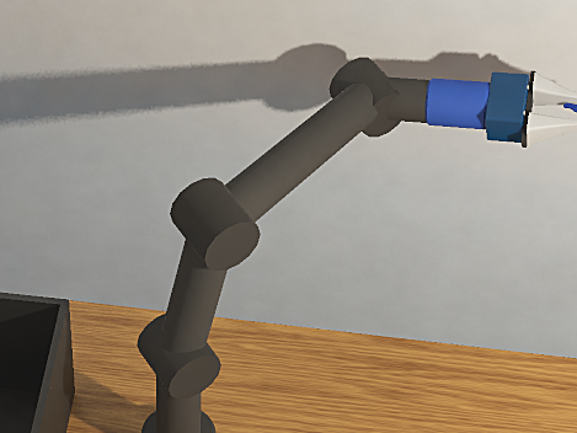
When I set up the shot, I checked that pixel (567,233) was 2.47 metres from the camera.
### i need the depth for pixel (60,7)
Around 2.27 metres.

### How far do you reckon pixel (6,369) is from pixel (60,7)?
Around 0.45 metres.

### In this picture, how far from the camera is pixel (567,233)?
2.47 metres.

